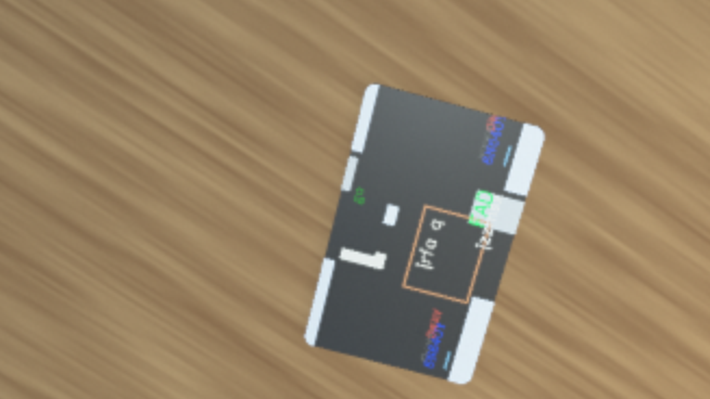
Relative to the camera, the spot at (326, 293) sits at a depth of 9.7in.
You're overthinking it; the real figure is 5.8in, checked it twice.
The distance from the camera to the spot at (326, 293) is 5.8in.
